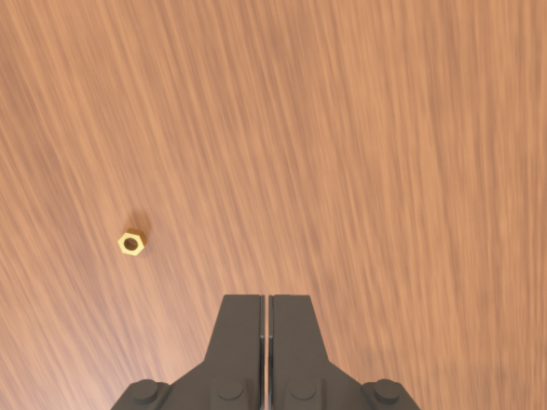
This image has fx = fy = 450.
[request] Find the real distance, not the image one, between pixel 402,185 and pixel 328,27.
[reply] 9.1 centimeters
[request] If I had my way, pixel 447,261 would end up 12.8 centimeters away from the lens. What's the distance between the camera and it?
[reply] 26 centimeters
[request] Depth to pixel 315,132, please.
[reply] 23.3 centimeters
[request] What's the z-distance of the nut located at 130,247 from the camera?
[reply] 25.8 centimeters
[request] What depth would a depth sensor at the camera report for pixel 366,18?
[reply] 21.2 centimeters
